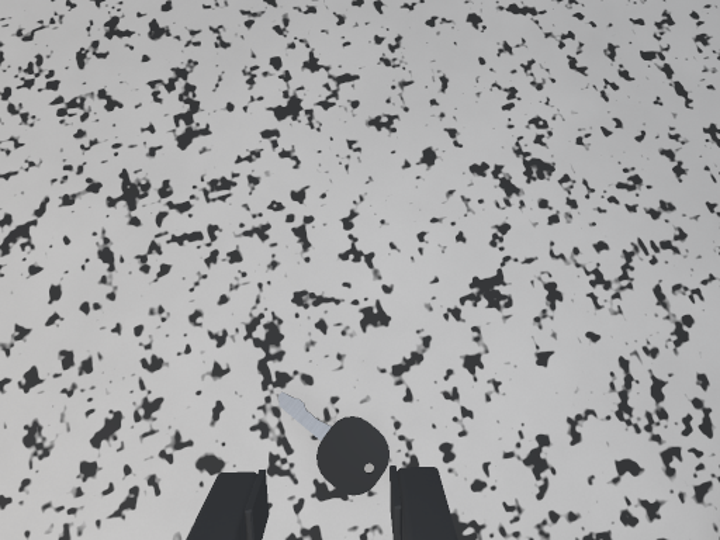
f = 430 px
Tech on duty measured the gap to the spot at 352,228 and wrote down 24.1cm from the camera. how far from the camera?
The z-distance from the camera to the spot at 352,228 is 24.1cm.
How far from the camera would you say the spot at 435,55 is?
The spot at 435,55 sits 27.1cm from the camera.
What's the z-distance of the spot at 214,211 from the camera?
The z-distance from the camera to the spot at 214,211 is 24.1cm.
